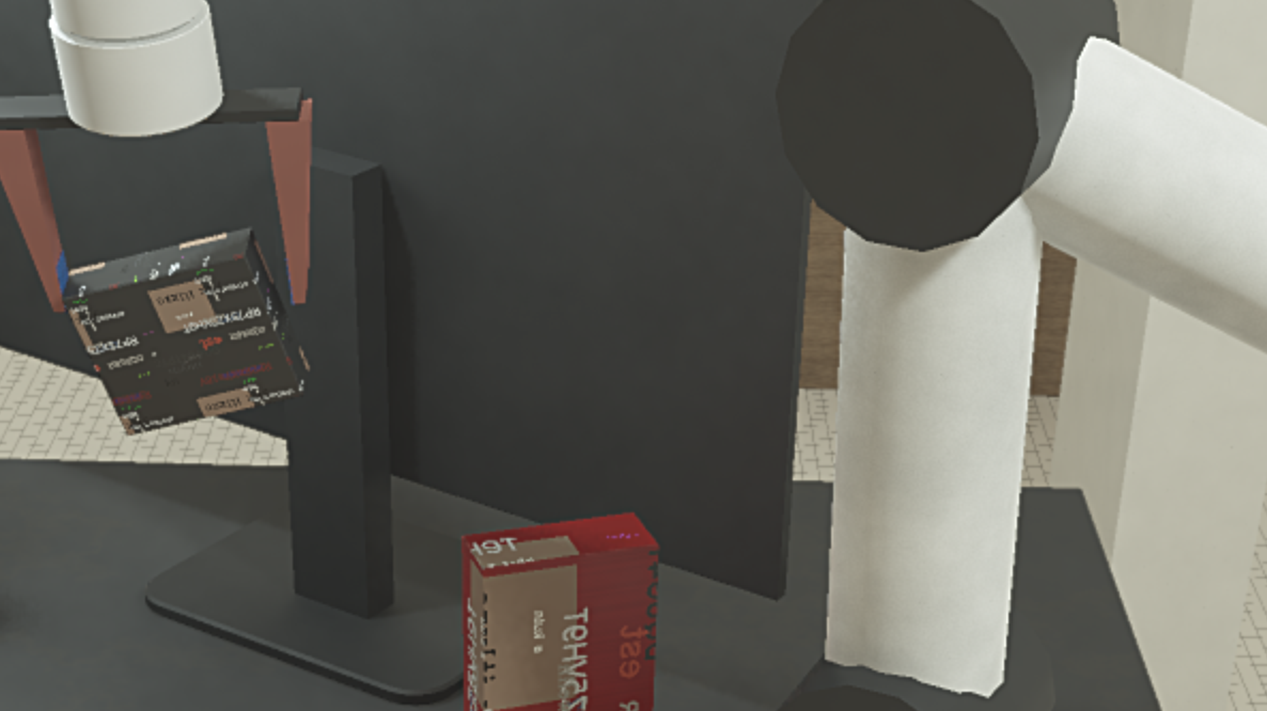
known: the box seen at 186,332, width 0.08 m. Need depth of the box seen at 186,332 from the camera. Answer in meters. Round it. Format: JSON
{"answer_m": 0.96}
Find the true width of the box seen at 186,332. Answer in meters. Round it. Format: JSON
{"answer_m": 0.08}
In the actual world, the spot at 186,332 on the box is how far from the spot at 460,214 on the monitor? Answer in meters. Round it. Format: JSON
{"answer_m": 0.19}
